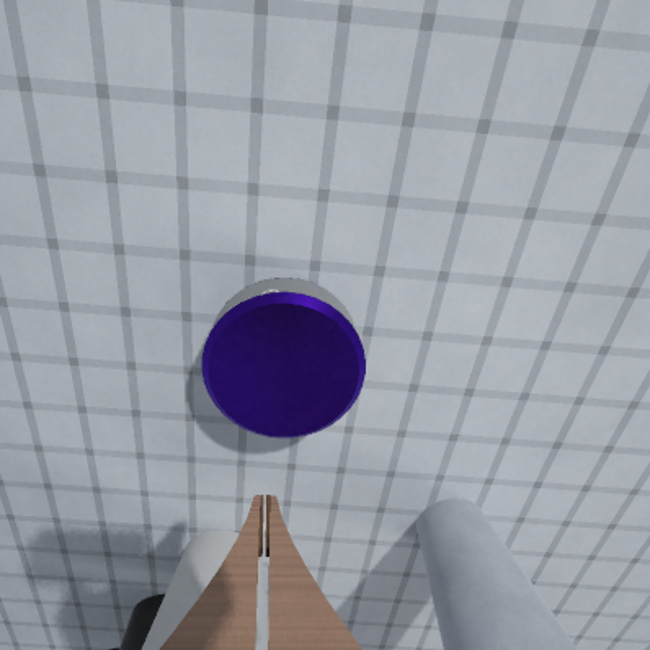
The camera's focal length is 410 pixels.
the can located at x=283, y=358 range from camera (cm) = 20.3
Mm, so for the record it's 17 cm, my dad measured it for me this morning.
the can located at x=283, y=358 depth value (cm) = 17
